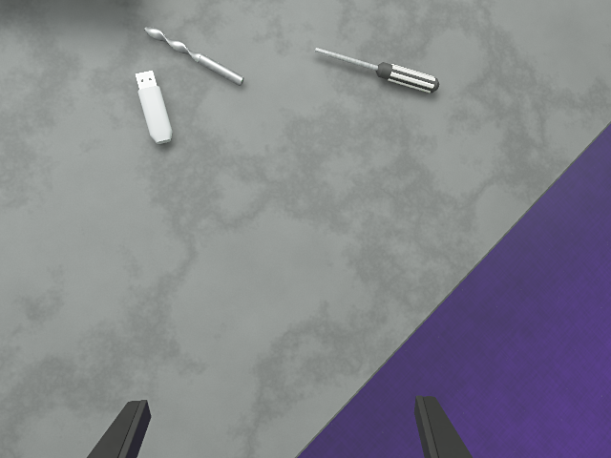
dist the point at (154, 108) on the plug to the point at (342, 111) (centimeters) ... 13.4
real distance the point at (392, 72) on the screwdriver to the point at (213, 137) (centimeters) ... 14
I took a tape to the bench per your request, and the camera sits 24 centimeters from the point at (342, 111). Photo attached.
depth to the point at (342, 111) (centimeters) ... 24
